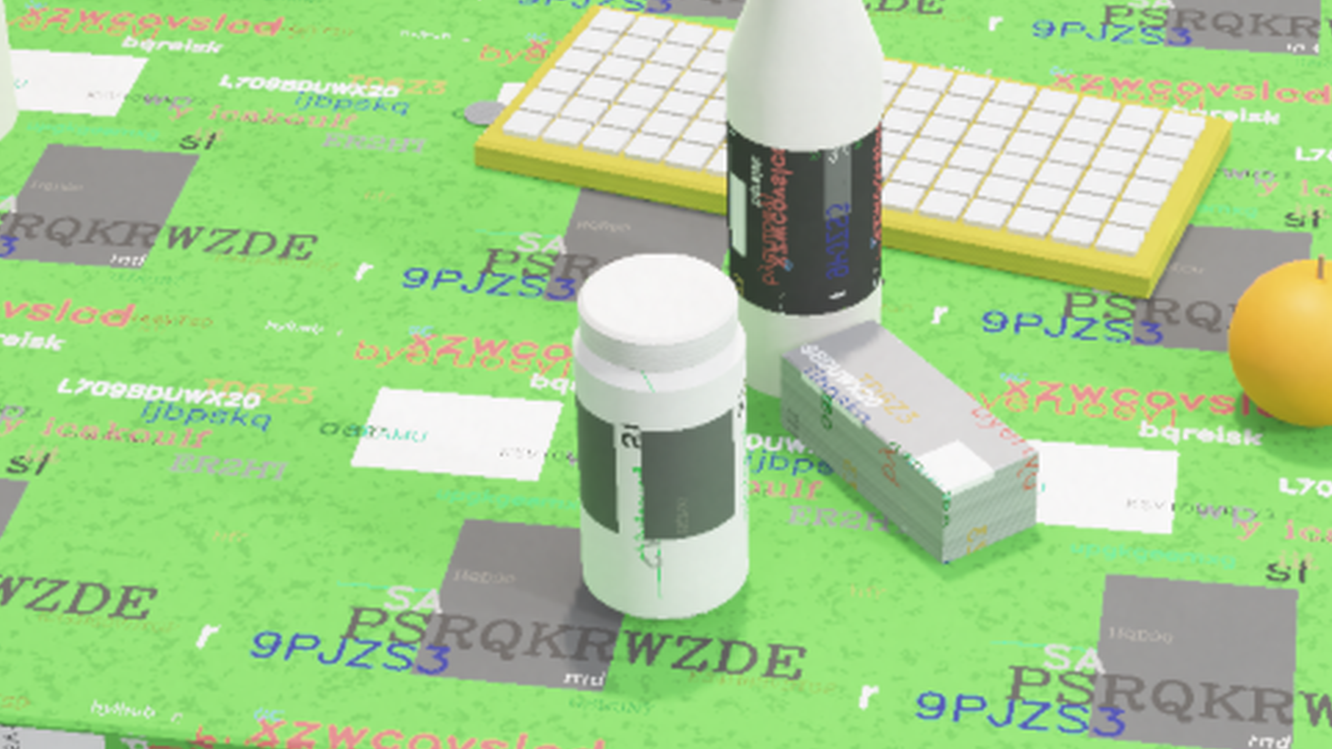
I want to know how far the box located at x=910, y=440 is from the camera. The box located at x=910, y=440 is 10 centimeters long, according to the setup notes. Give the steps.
Physical size = 10.0 cm (as stated)
Edges: (801, 346), (1017, 531)
Size in pixels = √((1017 − 801)² + (531 − 346)²) = 284 px
Focal length ≈ 3680 px
Depth = focal length × physical size ÷ size in pixels = 3680 × 10.0 ÷ 284 = 129.6 cm
